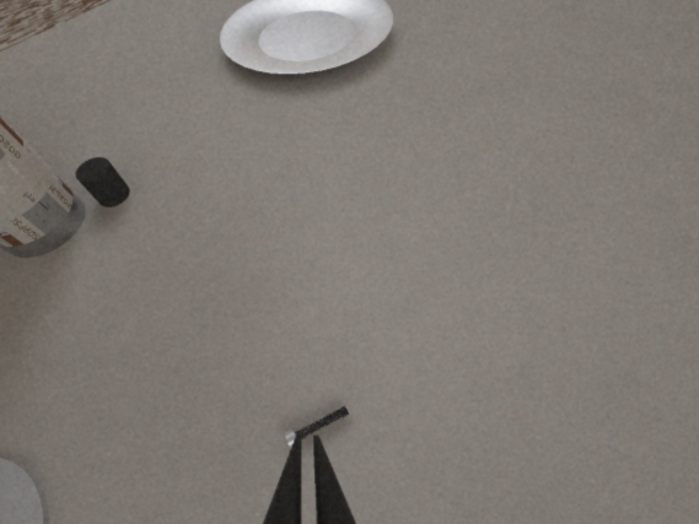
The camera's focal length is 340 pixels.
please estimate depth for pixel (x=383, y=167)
Approximately 290 millimeters.

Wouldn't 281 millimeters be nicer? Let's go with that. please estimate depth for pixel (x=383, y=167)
Approximately 290 millimeters.

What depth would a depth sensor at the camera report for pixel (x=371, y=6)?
Approximately 414 millimeters.

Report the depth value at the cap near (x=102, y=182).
Approximately 253 millimeters.

